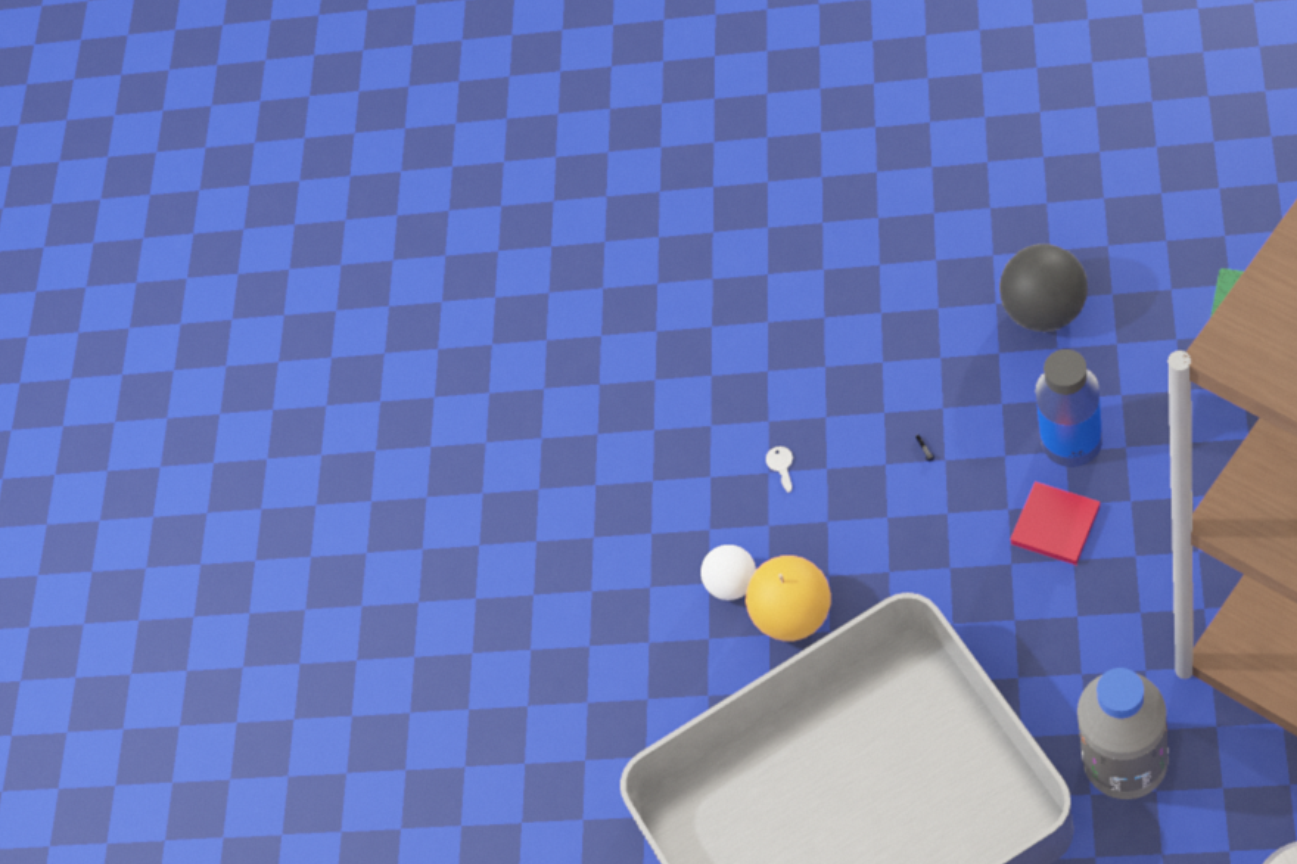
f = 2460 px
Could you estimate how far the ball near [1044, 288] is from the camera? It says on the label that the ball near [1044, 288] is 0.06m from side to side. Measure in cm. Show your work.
Real span = 6.0 cm, as given
Edges: (1000, 287), (1086, 287)
Span in the image = 1086 − 1000 = 86 px
Depth = focal length × real span ÷ span in the image = 2460 × 6.0 ÷ 86 = 171.6 cm
